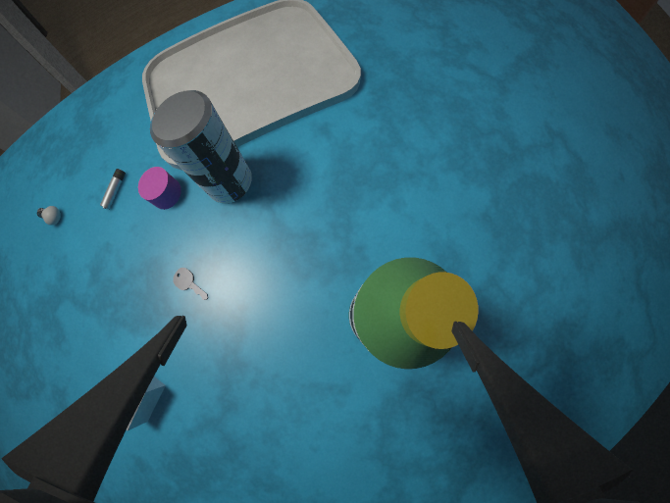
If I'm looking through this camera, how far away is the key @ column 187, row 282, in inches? 12.7 in
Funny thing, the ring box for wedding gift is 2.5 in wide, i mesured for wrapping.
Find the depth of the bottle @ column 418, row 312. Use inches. 4.9 in
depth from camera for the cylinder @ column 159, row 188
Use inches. 12.3 in
